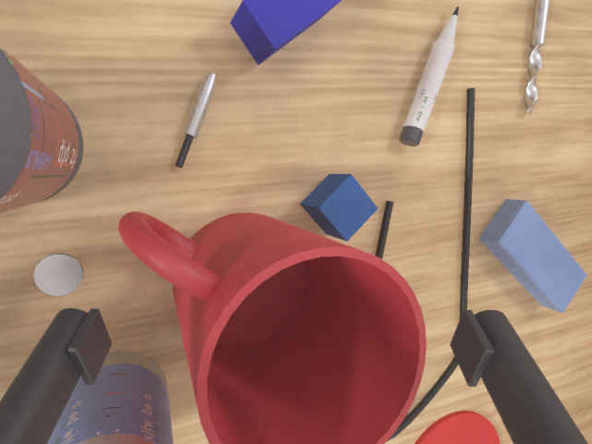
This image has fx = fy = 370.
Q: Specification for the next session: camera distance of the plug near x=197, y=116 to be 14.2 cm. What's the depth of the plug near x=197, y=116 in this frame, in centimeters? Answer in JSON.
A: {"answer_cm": 19.2}
